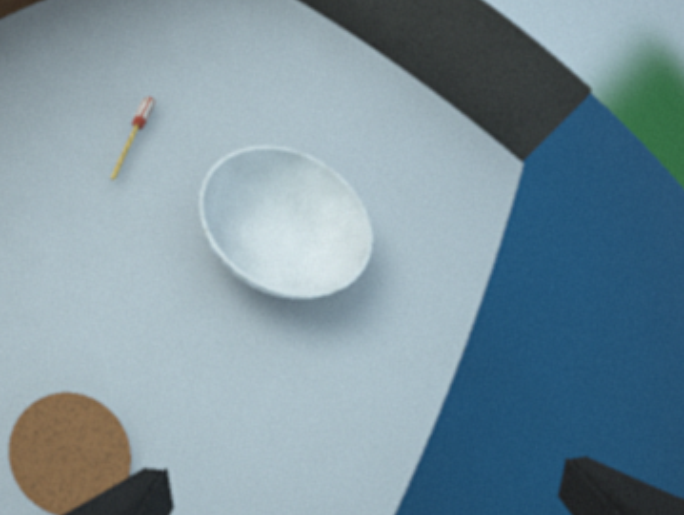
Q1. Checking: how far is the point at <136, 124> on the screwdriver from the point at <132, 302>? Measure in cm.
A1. 19.5 cm.

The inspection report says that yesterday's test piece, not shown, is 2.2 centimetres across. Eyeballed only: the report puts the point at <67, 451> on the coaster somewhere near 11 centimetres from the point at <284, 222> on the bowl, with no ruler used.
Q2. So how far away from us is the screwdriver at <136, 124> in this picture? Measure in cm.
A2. 44.6 cm.

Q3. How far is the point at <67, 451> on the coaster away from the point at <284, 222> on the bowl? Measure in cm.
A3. 28.9 cm.

